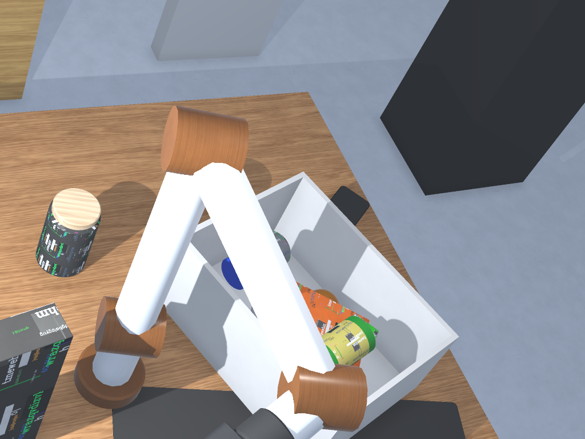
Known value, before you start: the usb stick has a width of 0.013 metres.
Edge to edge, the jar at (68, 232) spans 0.08 metres.
